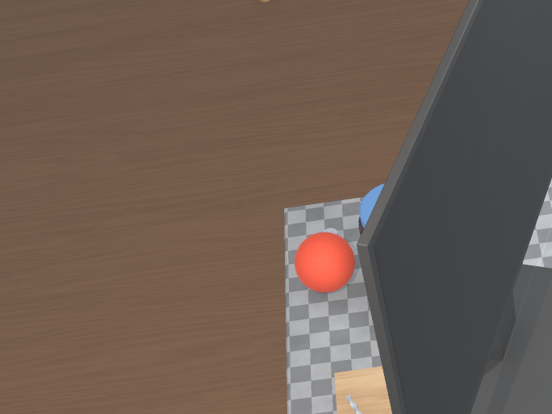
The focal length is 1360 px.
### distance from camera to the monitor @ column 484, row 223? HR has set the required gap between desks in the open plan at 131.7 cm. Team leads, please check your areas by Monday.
About 119.2 cm

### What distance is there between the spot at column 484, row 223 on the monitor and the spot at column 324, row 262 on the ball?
About 30 cm

